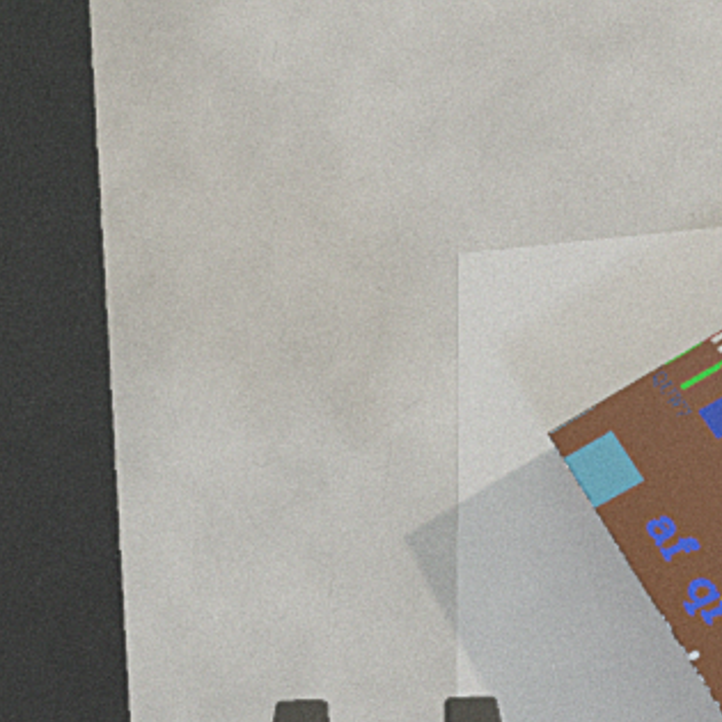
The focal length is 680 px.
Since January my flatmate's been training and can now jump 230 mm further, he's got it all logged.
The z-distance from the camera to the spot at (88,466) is 1357 mm.
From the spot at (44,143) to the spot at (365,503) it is 1592 mm.
